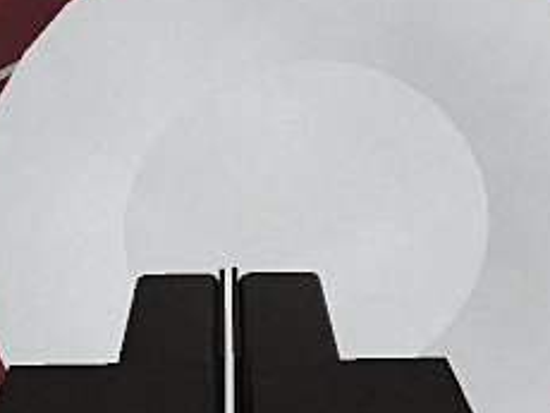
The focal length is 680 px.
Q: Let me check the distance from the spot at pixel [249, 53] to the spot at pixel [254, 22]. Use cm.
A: approximately 1 centimeter
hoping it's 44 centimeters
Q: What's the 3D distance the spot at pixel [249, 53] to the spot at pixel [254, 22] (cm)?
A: approximately 1 centimeter
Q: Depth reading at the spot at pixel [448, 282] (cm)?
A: approximately 22.9 centimeters
